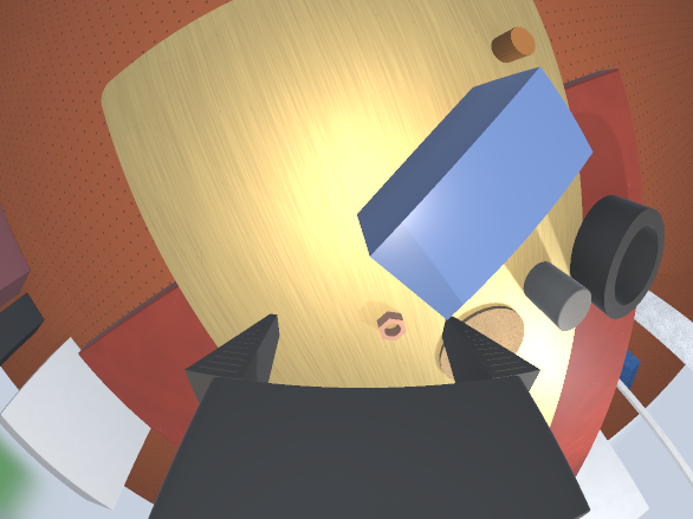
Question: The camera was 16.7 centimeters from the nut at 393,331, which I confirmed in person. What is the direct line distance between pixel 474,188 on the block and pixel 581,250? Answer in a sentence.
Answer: Going straight from pixel 474,188 on the block to pixel 581,250 covers 13.4 centimeters.

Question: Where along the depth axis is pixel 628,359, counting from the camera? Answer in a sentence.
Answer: Seen from the camera, pixel 628,359 lies at a depth of 96.2 centimeters.

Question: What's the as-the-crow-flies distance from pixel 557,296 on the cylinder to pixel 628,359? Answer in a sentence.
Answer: The vector from pixel 557,296 on the cylinder to pixel 628,359 has a length of 175.1 centimeters.

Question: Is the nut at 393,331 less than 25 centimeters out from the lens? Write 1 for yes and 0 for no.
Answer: 1

